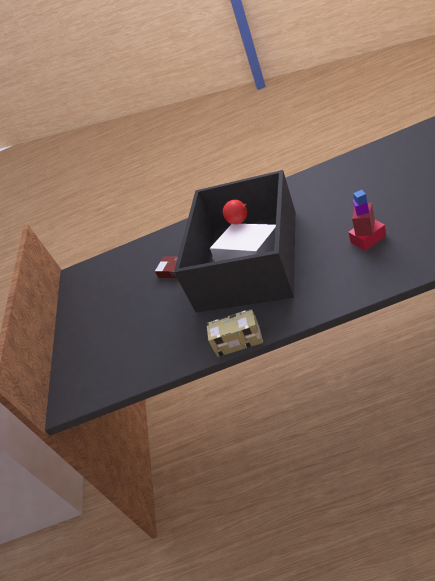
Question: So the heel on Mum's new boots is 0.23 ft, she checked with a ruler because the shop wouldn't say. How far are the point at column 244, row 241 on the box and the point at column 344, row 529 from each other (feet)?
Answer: 3.3 ft

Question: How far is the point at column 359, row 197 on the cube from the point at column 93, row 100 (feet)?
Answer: 14.3 ft

